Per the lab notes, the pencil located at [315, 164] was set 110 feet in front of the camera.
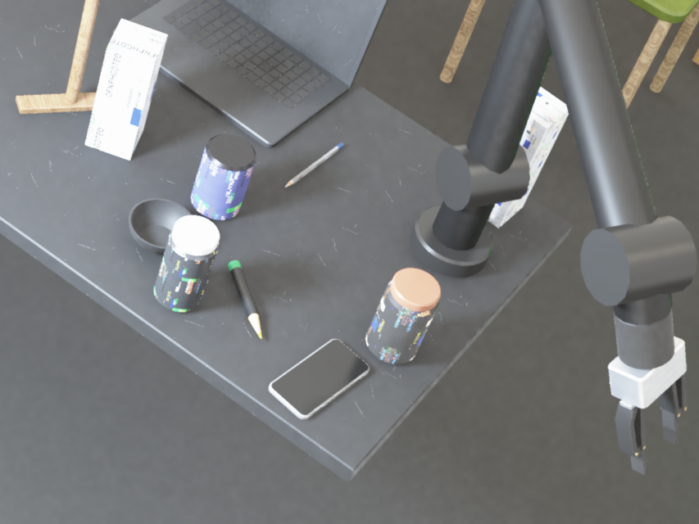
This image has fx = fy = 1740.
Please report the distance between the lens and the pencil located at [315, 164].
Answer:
That 110 feet doesn't fit this picture. I'd estimate 8.7 feet.
